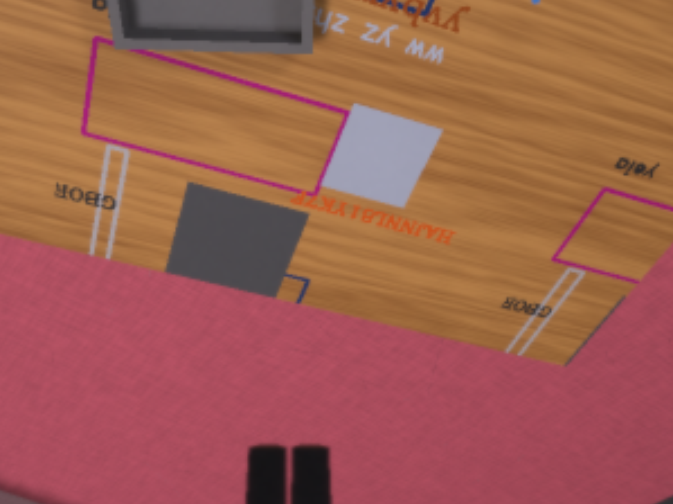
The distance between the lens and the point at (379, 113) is 40.7 cm.
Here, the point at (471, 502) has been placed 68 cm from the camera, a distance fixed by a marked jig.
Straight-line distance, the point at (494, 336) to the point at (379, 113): 21 cm.
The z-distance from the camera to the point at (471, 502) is 68 cm.
